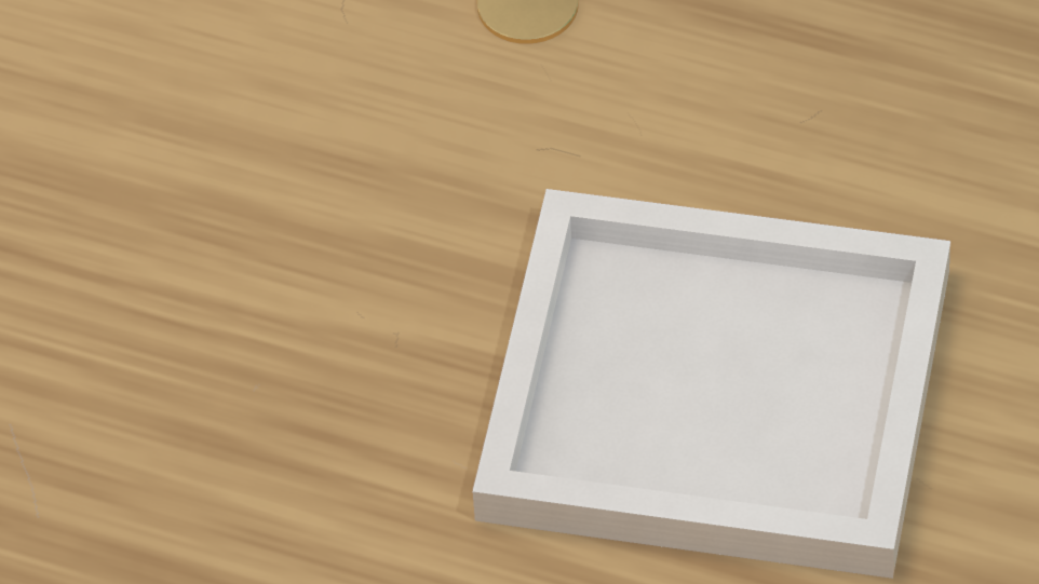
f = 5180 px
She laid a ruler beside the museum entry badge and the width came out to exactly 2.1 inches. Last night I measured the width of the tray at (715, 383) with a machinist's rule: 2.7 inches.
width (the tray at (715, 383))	2.7 inches.
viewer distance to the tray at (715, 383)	33.5 inches.
